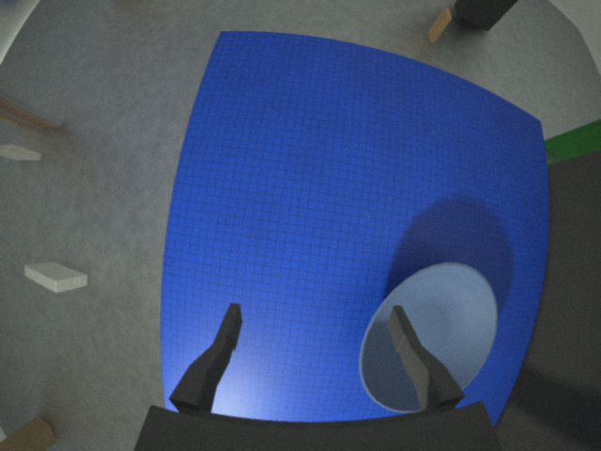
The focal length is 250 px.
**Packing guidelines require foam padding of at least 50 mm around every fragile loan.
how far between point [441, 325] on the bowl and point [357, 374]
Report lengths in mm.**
125 mm

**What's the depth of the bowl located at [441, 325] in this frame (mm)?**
274 mm

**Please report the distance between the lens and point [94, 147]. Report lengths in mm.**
1107 mm

